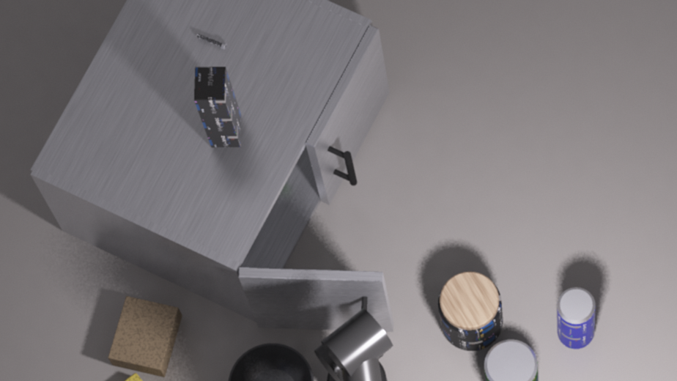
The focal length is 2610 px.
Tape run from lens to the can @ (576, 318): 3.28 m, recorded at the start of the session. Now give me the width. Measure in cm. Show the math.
Depth = 328.0 cm (from the question)
Opposite edges: (557, 318), (594, 318)
Size in the image = 594 - 557 = 37 px
Actual size = depth * size in the image / focal length = 328.0 * 37 / 2610 = 4.6 cm
